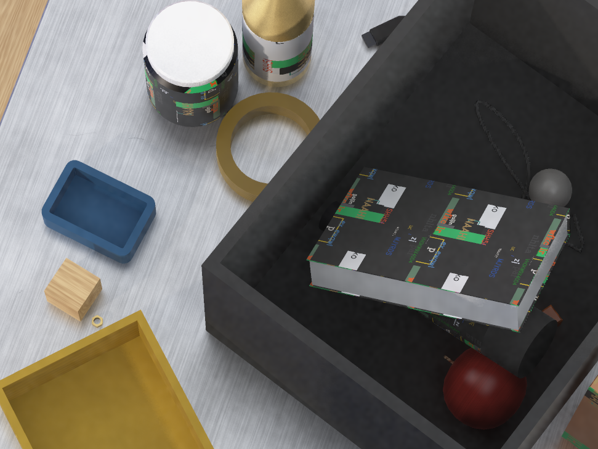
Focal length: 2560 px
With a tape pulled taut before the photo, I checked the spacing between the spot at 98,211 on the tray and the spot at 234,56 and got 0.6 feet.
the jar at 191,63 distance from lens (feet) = 6.9
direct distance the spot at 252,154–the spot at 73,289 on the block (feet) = 0.7
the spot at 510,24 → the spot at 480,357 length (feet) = 1
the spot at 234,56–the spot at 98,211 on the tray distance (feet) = 0.6
